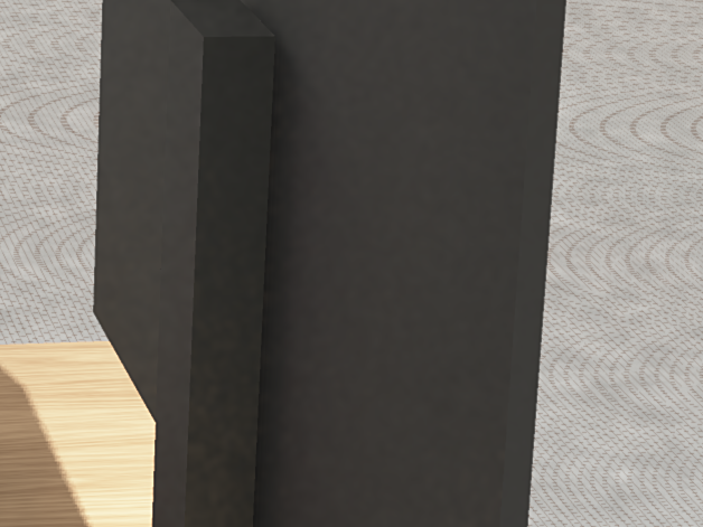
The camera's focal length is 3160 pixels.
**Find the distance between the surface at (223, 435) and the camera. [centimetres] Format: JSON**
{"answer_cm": 111.3}

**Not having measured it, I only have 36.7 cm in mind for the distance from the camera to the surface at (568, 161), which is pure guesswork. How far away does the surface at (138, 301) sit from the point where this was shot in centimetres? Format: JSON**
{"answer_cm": 132.7}

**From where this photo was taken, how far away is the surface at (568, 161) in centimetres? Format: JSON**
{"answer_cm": 449.8}

